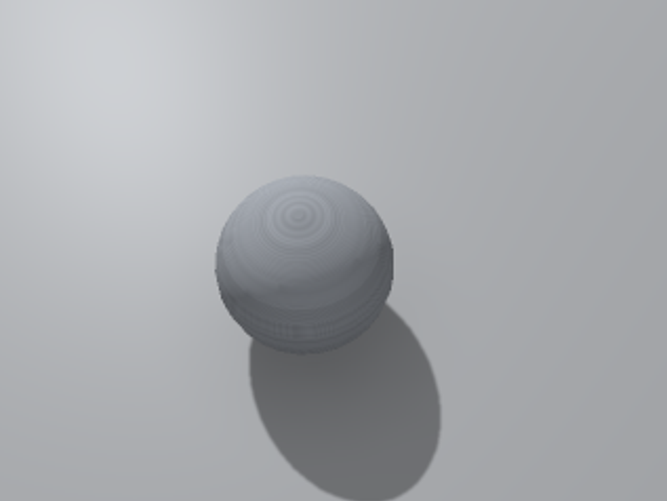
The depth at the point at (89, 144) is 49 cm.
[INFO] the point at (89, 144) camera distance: 49 cm
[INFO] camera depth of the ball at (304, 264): 37.4 cm
